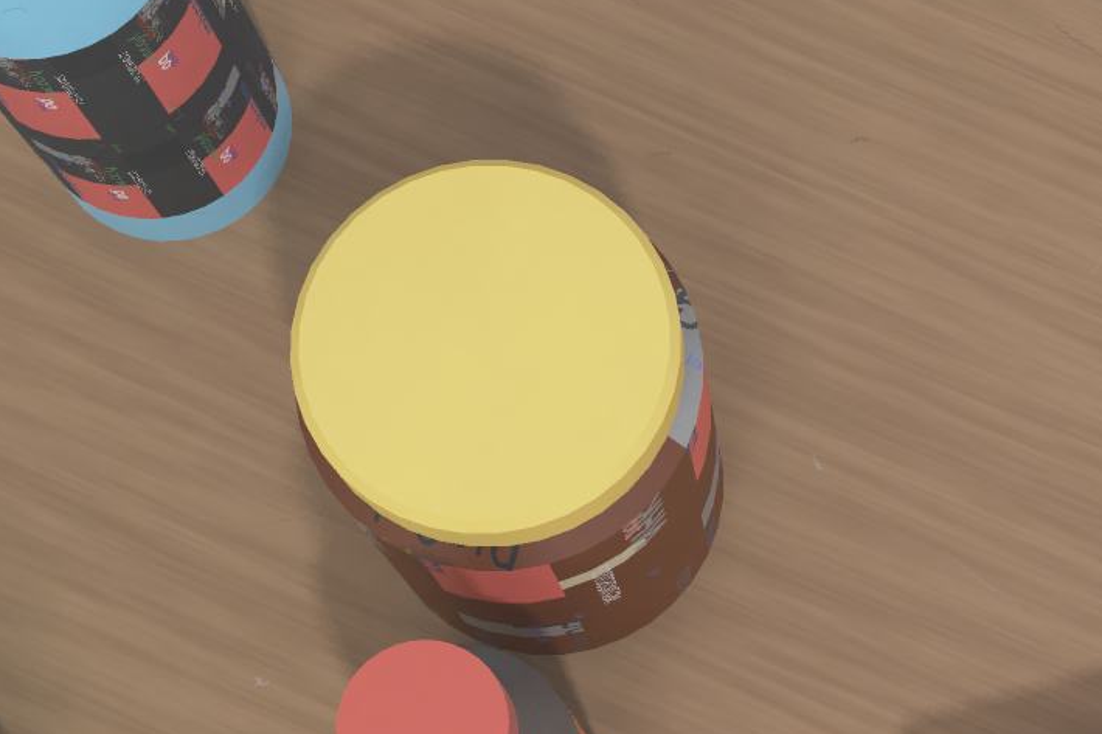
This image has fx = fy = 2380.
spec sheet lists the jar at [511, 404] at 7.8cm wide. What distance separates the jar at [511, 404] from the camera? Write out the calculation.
Physical span ≈ 7.8 cm (from the question)
Endpoints: (365, 530), (676, 273)
Span in the image = √((676 − 365)² + (530 − 273)²) = 403 px
Depth = focal length × physical span ÷ span in the image = 2380 × 7.8 ÷ 403 = 46.1 cm
